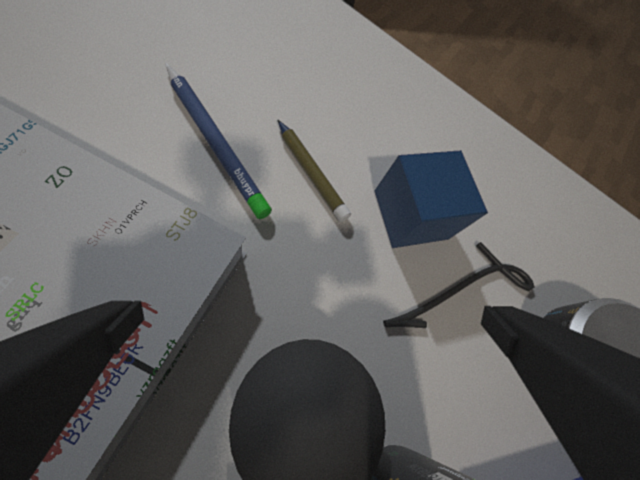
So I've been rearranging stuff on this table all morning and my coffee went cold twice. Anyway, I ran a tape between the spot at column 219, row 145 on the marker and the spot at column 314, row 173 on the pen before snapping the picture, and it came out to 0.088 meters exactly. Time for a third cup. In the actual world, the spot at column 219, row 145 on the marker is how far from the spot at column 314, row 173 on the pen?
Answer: 0.088 meters
